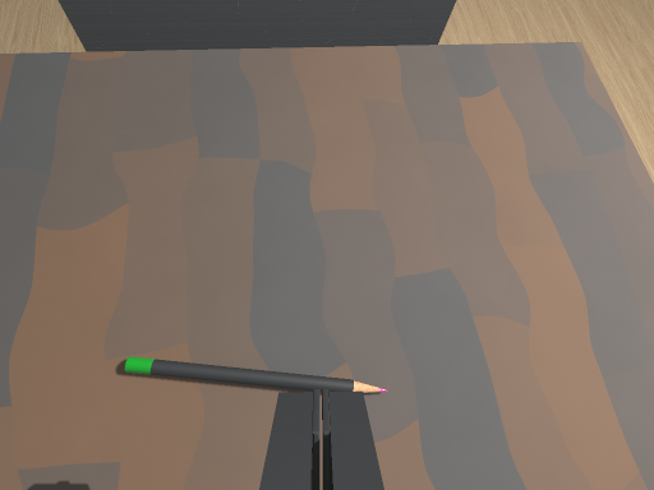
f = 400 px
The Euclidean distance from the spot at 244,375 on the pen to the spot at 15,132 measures 22.9 cm.
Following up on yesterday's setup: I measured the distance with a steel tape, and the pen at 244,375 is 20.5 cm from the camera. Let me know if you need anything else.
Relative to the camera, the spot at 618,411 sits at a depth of 22.5 cm.
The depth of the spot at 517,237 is 26.2 cm.
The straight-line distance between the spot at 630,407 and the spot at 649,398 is 1.4 cm.
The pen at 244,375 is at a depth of 20.5 cm.
